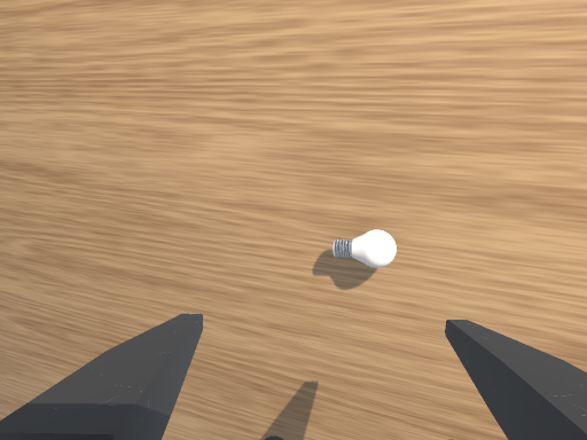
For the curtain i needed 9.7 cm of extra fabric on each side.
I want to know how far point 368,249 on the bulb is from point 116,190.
20.3 cm
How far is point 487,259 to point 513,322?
4.5 cm
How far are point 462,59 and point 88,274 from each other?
34 cm
